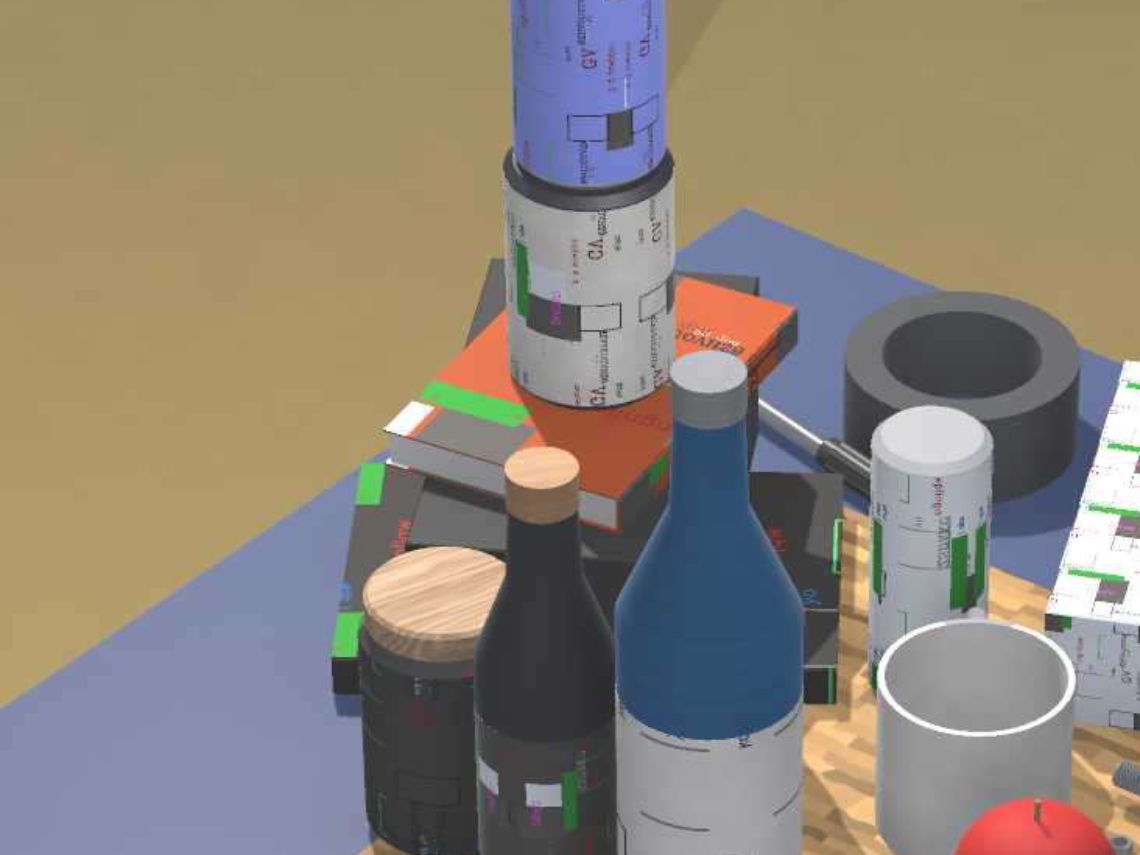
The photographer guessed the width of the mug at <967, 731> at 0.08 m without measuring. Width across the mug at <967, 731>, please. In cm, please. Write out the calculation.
Distance from the camera ~ 246.2 cm
Edge pixels: (877, 739), (1072, 743)
Span in pixels = sqrt((1072 - 877)**2 + (743 - 739)**2) = 195 px
Focal length ~ 5780 px
True span = distance from the camera * span in pixels / focal length = 246.2 * 195 / 5780 = 8.3 cm
